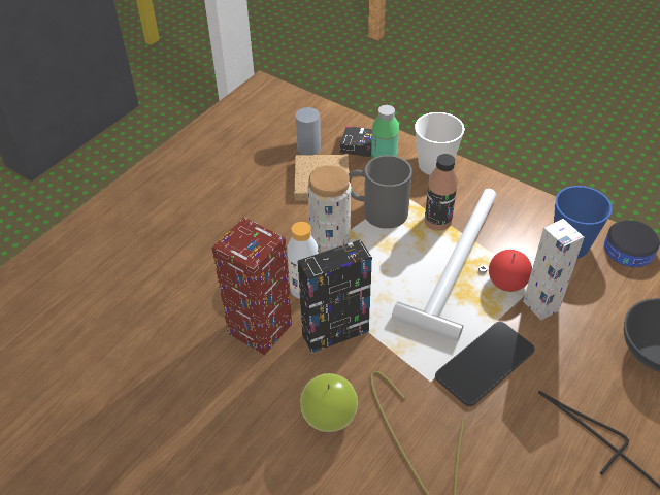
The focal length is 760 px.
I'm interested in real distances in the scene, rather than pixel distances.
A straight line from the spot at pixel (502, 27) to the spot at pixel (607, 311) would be 2465 millimetres long.
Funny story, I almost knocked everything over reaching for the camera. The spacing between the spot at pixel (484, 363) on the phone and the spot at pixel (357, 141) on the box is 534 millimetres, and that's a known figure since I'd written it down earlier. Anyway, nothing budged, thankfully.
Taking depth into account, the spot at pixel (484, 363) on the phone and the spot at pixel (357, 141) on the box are 534 millimetres apart.
